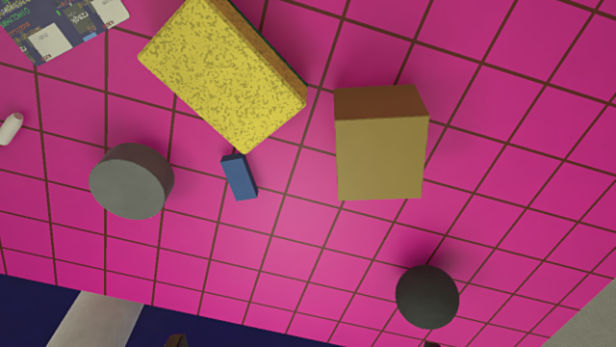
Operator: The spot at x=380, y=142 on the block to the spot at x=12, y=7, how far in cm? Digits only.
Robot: 25.8
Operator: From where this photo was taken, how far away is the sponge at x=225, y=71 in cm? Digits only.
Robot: 24.8
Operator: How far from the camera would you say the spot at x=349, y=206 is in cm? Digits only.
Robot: 34.8
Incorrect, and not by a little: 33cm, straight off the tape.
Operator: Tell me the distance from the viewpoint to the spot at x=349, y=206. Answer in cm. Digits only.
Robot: 33
